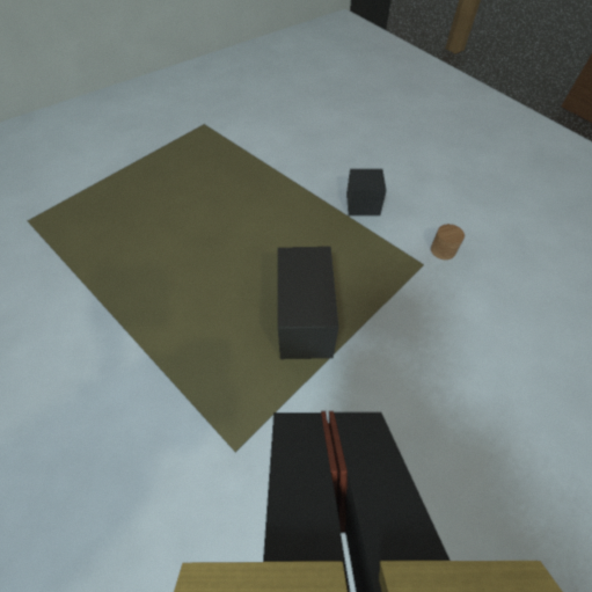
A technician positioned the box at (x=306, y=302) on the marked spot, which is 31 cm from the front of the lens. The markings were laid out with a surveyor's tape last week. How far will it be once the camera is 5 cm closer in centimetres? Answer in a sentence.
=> That would be 26 cm.
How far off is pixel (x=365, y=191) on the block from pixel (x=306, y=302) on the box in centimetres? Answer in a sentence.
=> From pixel (x=306, y=302) on the box to pixel (x=365, y=191) on the block it is 16.9 cm.
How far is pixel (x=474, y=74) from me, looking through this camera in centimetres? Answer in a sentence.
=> Seen from the camera, pixel (x=474, y=74) lies at a depth of 182.4 cm.
